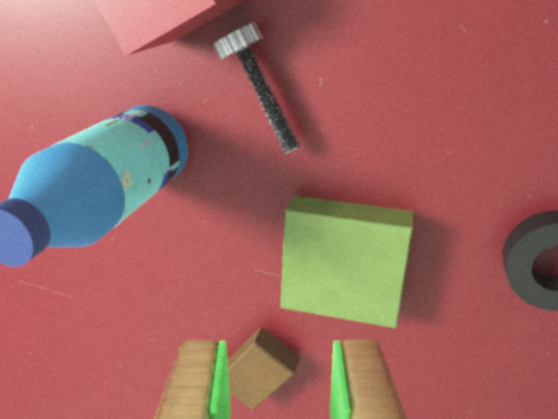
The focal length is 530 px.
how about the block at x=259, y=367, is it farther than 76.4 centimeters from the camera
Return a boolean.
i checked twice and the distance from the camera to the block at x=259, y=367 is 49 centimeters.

false

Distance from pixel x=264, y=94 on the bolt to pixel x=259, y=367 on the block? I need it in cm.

25.2 centimeters

